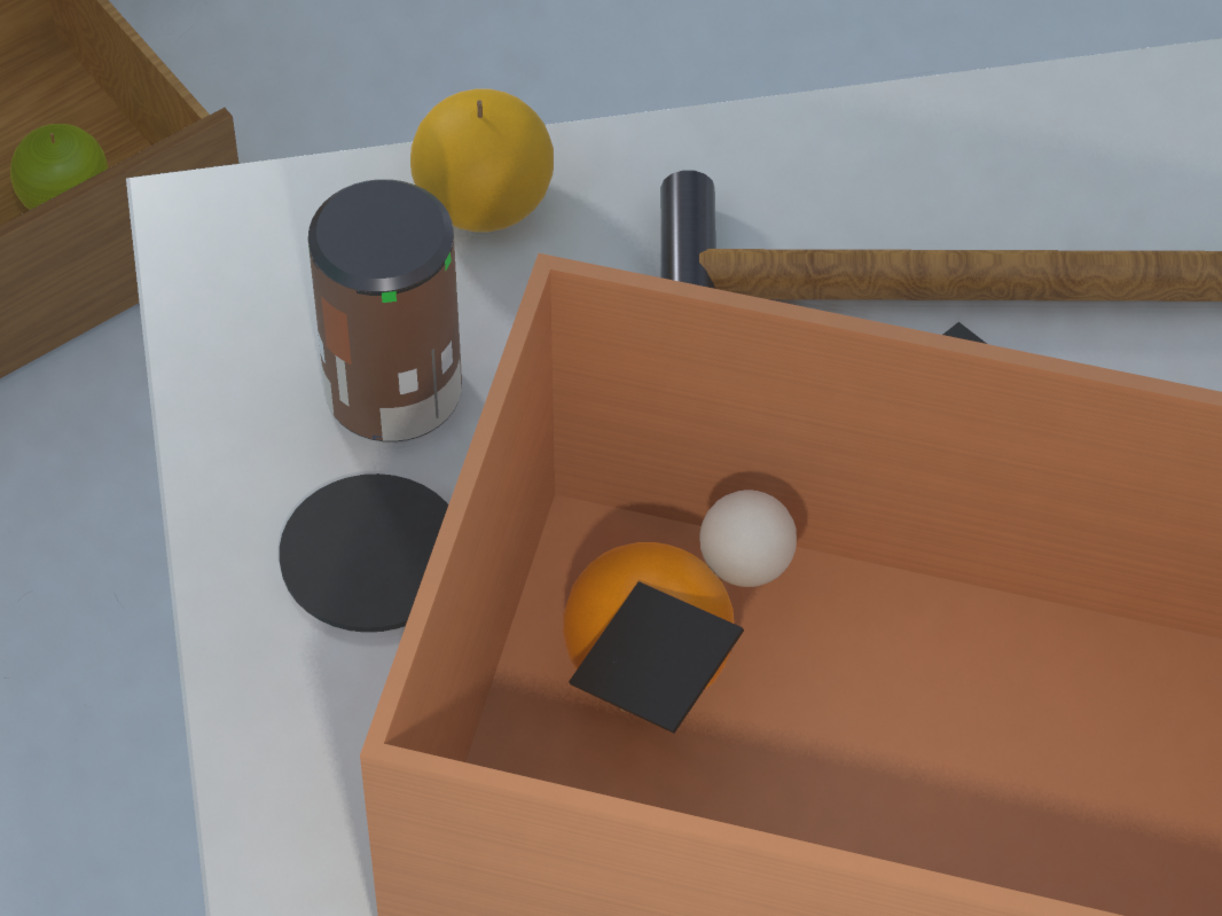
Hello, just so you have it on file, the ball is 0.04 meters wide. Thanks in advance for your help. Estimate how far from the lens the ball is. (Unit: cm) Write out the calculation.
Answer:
True size = 4.0 cm (as stated)
Edge pixels: (714, 504), (782, 572)
Apparent size = √((782 - 714)² + (572 - 504)²) = 96 px
Focal length ≈ 3410 px
Depth = focal length · true size / apparent size = 3410 · 4.0 / 96 = 142.1 cm
